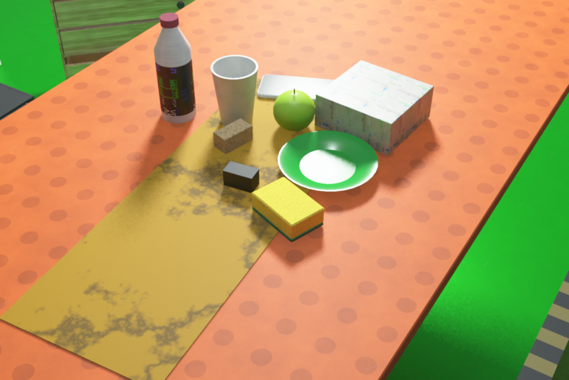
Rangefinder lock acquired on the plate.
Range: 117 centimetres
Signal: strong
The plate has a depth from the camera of 117 centimetres.
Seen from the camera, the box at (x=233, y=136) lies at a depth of 118 centimetres.
